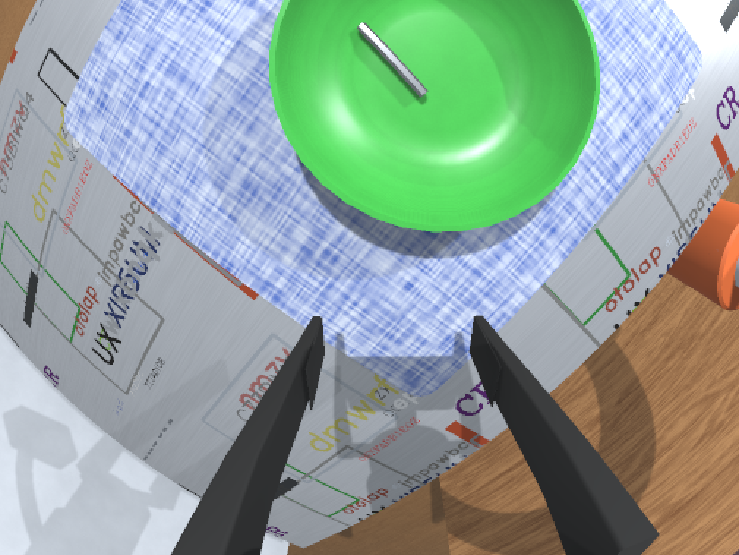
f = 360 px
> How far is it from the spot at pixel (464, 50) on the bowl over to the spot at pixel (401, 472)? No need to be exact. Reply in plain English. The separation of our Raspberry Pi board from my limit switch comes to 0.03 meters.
As the crow flies, the spot at pixel (464, 50) on the bowl to the spot at pixel (401, 472) is 0.32 meters.
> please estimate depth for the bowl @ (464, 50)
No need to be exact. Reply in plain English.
The distance between the lens and the bowl @ (464, 50) is 0.16 meters.
